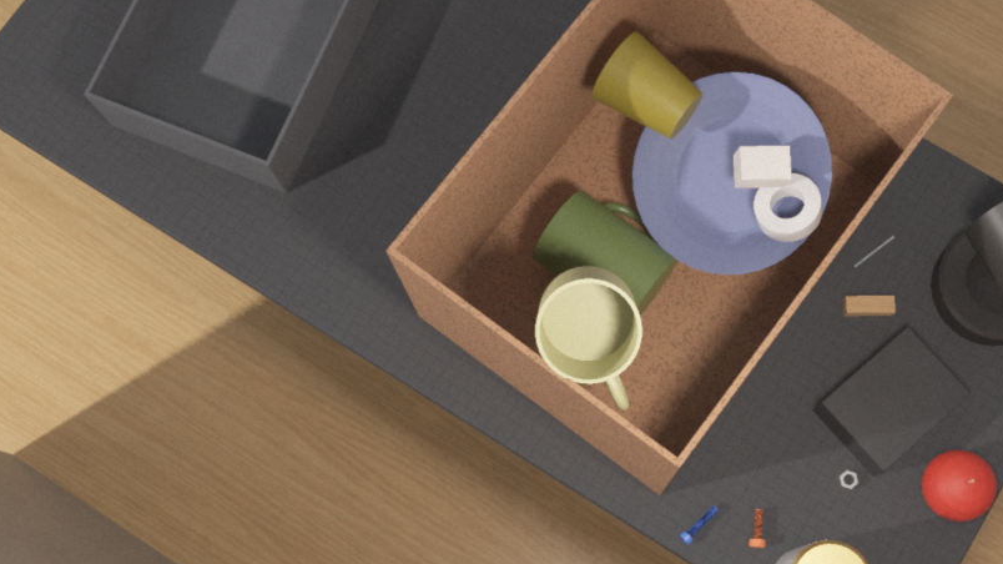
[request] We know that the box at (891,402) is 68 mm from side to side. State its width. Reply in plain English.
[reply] 68 mm wide.
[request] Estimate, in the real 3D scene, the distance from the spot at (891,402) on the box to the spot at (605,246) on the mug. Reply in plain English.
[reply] Straight line: 244 mm.
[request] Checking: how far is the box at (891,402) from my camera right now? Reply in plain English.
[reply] The depth is 889 mm.
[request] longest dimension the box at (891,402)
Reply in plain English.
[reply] It's 96 mm long.
